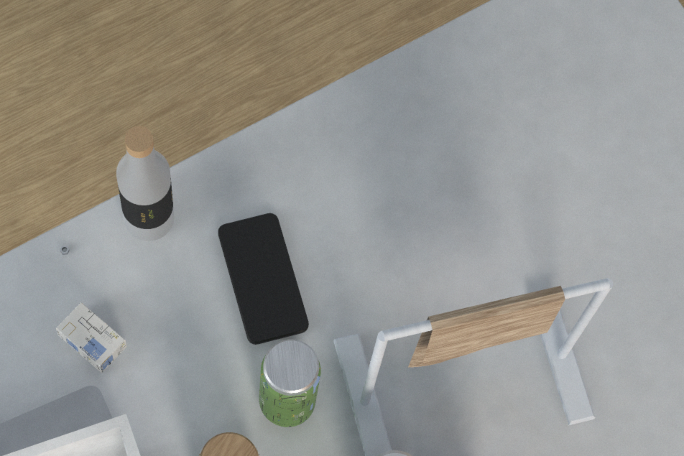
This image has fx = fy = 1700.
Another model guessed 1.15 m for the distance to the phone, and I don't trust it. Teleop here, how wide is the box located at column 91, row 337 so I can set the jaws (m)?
around 0.05 m
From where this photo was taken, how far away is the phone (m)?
around 1.99 m
